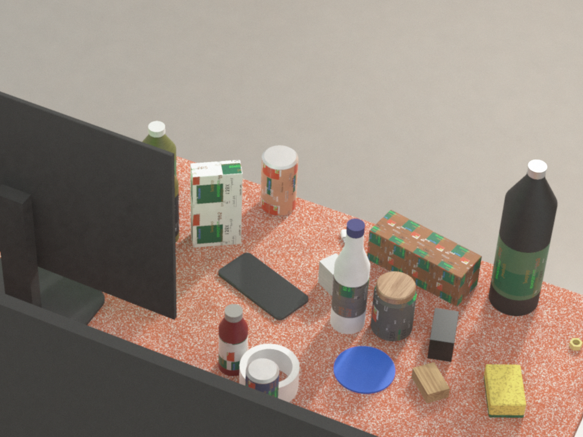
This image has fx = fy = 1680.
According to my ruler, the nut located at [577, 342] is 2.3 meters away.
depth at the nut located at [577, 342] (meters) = 2.3
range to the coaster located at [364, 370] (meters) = 2.25
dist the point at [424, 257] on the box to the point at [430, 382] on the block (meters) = 0.2
